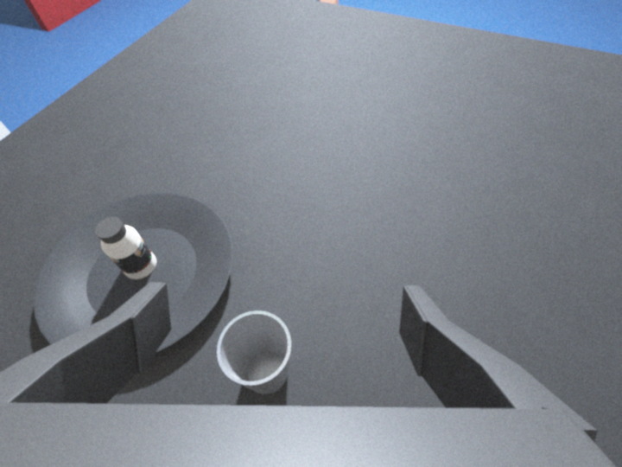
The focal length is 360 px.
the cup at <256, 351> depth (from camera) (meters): 0.413
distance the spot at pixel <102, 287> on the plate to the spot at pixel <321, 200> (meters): 0.325
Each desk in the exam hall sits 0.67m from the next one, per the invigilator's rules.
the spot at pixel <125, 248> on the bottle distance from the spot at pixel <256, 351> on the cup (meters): 0.197
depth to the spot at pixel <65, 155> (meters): 0.627
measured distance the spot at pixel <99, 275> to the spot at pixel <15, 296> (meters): 0.108
